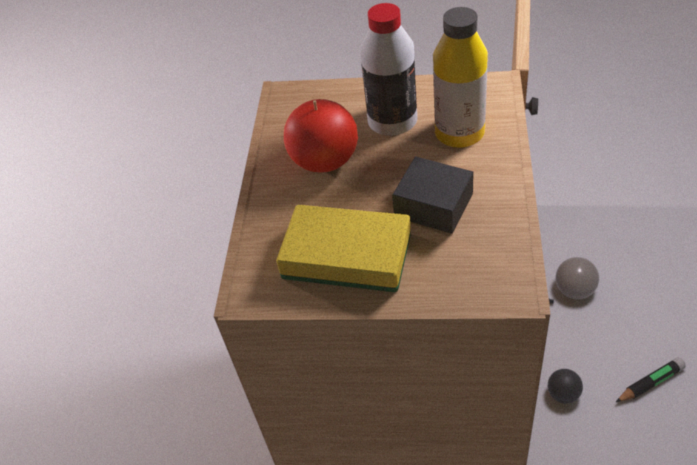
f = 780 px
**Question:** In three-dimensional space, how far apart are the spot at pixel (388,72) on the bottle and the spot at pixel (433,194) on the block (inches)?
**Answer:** 5.1 in.

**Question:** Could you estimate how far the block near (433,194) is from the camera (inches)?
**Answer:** 27 in.

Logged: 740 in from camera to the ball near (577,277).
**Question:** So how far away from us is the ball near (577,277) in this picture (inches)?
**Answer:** About 47.1 in, going by the photo. Is 740 in a typo?

